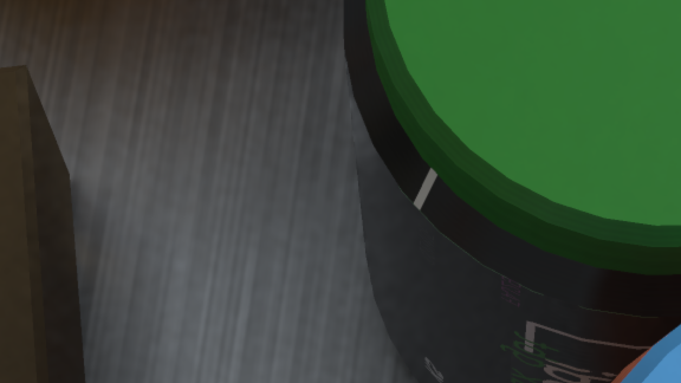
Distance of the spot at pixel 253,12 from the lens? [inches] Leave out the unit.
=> 18
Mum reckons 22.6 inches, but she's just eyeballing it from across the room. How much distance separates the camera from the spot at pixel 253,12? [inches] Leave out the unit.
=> 18
